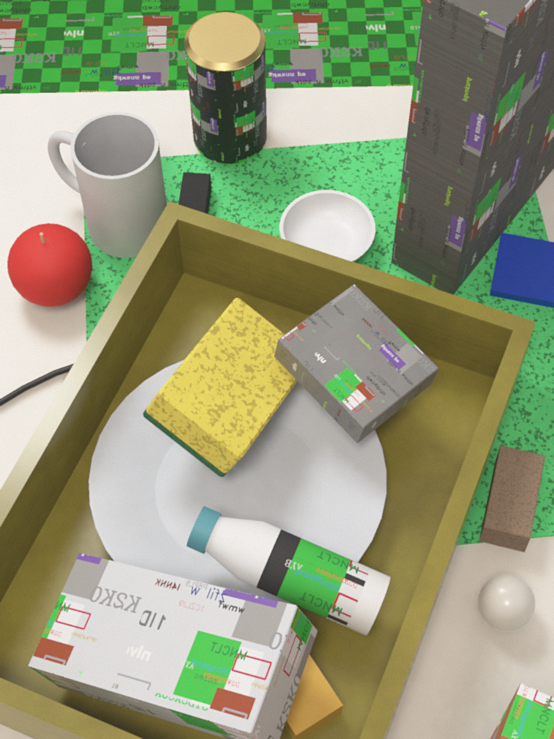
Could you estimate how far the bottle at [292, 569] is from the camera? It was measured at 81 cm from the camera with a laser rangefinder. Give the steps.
Depth ≈ 81.0 cm (given)
No estimate is needed, so the answer is 81.0 cm.
